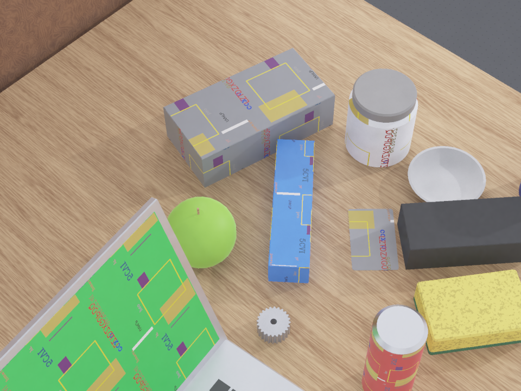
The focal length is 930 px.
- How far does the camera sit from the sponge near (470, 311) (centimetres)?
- 100.5 cm.
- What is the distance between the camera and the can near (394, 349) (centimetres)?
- 87.3 cm.
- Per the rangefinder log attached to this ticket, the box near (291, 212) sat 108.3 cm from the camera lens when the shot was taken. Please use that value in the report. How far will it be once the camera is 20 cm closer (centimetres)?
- 88.3 cm.
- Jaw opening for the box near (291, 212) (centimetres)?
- 4.5 cm.
